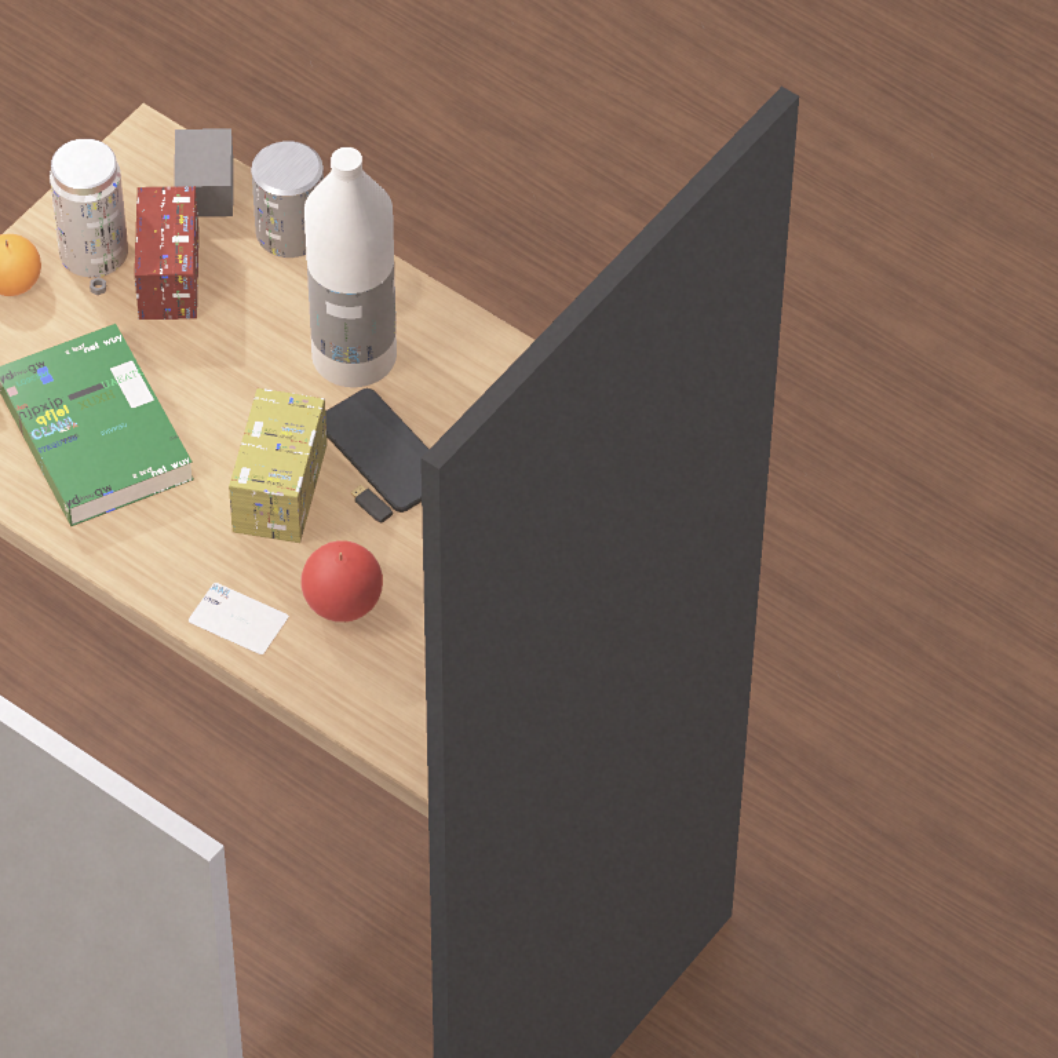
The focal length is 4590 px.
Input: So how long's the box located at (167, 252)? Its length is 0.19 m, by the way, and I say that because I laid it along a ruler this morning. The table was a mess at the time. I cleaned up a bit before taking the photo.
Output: 0.19 m
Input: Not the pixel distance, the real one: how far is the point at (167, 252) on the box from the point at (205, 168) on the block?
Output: 0.19 m
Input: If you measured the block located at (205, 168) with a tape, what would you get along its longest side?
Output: 0.13 m
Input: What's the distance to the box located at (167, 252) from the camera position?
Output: 6.56 m
